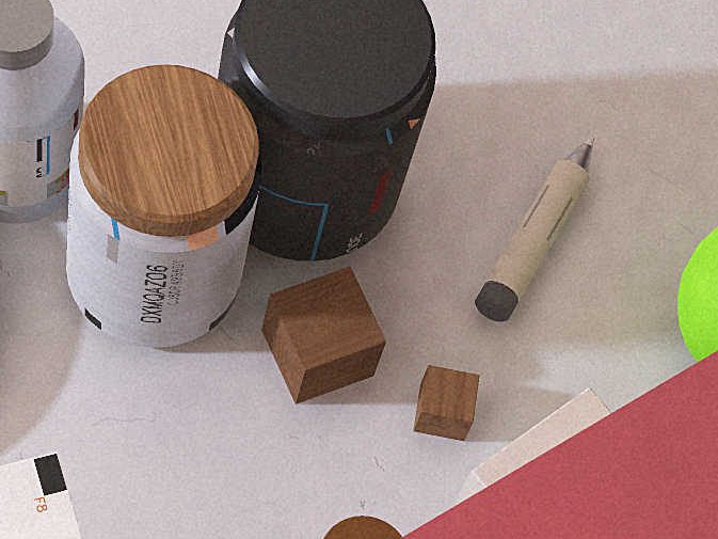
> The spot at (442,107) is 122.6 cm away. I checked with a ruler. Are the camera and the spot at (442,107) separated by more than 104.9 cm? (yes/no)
Yes.
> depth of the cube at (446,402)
112 cm.
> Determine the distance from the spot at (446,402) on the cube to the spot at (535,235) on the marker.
I get 11.3 cm.
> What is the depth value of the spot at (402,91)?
105.4 cm.
